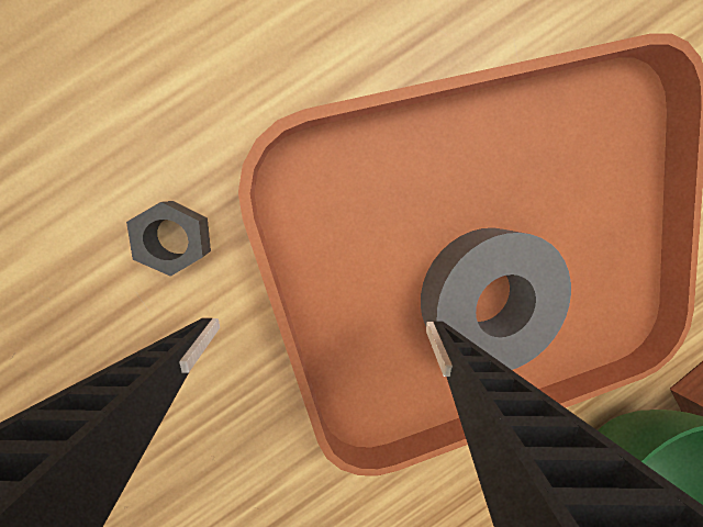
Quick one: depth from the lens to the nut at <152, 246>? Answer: About 12.6 cm
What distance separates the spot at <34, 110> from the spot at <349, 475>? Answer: About 22.7 cm
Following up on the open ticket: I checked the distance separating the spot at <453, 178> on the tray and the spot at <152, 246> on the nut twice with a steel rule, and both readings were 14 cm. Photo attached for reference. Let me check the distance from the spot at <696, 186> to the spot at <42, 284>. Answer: About 32 cm
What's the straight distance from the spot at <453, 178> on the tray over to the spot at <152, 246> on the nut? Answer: 14 cm
